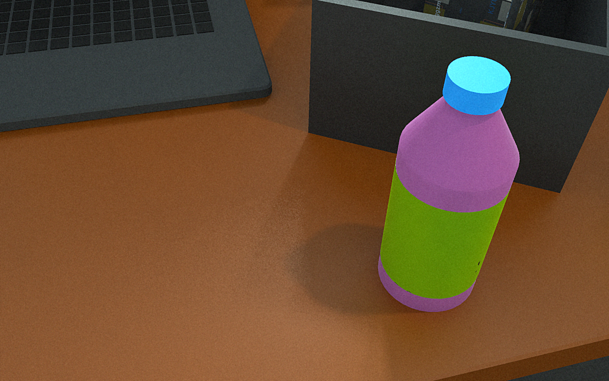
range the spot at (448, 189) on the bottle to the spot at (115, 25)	41 cm
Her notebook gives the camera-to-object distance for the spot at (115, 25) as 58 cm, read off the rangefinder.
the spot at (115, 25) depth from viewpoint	58 cm
